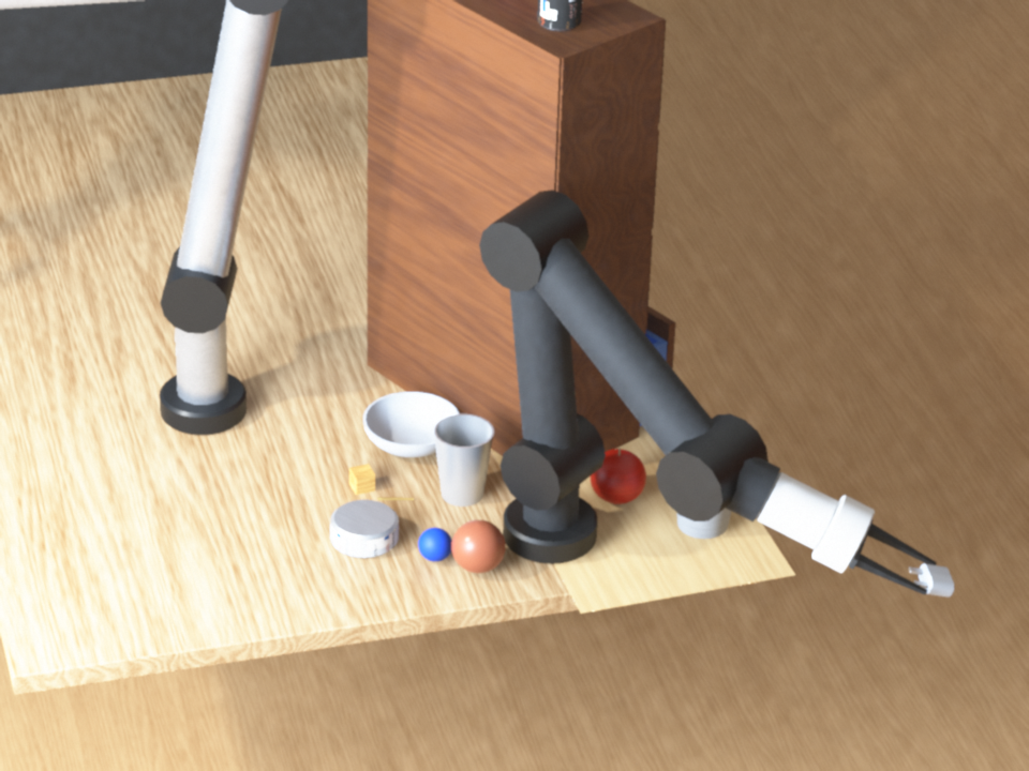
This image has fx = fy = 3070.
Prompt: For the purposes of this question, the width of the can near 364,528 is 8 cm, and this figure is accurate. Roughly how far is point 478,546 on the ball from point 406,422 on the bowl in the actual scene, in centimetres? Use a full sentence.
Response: A string stretched from point 478,546 on the ball to point 406,422 on the bowl would measure 33 cm.

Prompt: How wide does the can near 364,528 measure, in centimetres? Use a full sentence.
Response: In reality, the can near 364,528 is 8 cm wide.

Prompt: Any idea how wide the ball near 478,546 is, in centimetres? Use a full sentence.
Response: Edge to edge, the ball near 478,546 spans 6 cm.

